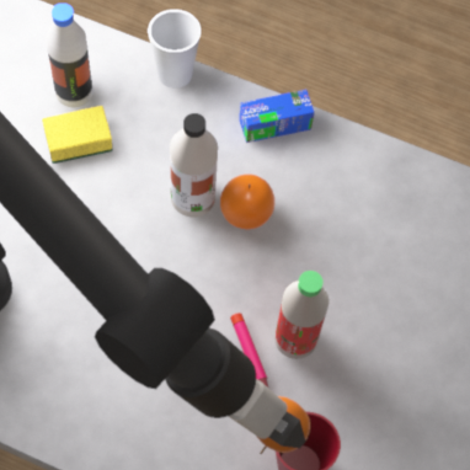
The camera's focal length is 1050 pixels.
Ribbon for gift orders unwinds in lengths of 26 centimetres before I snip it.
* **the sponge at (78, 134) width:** 9 centimetres.
